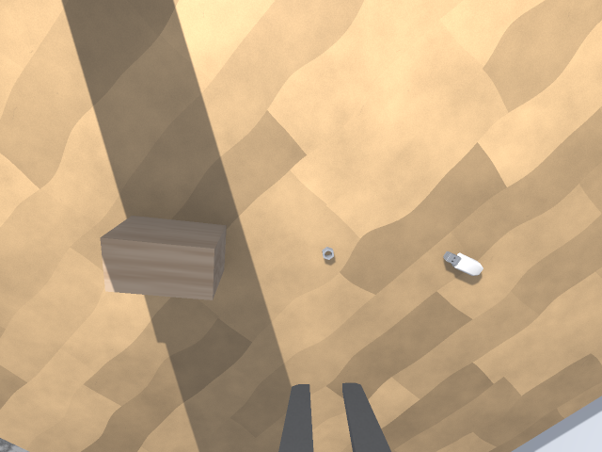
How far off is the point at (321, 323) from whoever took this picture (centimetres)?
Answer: 31.5 centimetres.
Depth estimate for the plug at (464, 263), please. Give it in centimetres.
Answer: 28.6 centimetres.
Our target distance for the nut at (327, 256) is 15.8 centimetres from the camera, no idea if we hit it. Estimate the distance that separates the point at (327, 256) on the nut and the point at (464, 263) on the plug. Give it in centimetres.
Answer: 12.3 centimetres.
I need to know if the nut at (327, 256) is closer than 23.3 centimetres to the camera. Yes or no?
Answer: No.
